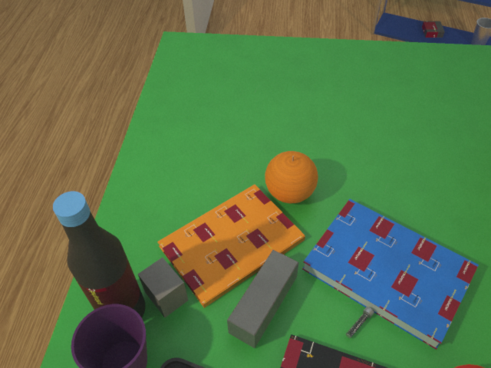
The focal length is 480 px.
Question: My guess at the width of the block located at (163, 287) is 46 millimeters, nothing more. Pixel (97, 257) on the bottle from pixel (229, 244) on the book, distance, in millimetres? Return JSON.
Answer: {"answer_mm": 225}

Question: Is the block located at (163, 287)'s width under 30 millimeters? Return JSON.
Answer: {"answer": false}

